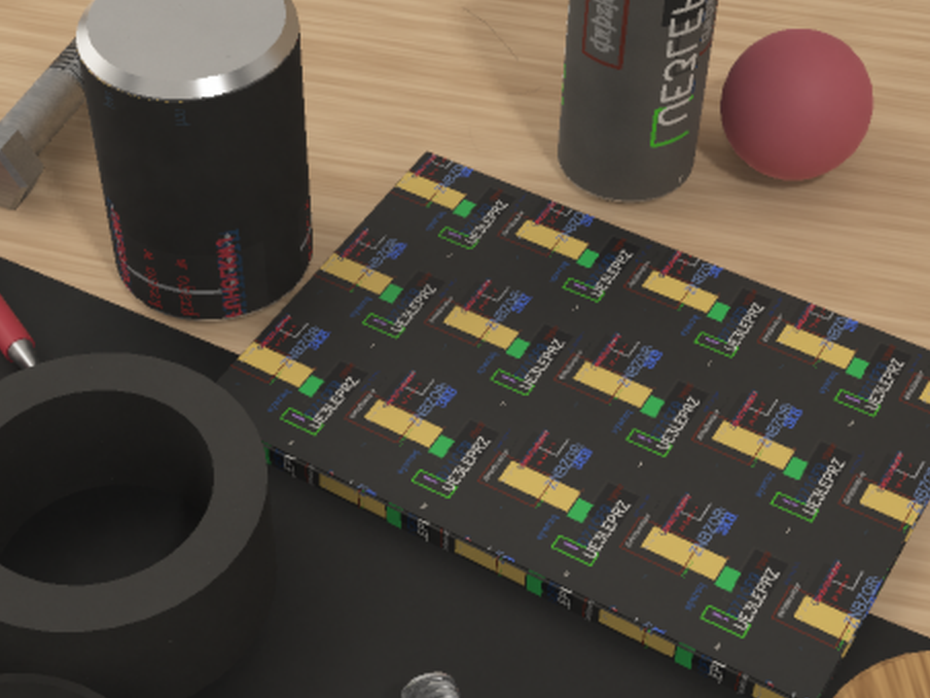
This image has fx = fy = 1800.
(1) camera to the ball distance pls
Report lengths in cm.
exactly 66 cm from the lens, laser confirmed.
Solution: 66 cm
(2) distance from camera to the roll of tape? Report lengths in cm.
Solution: 59 cm
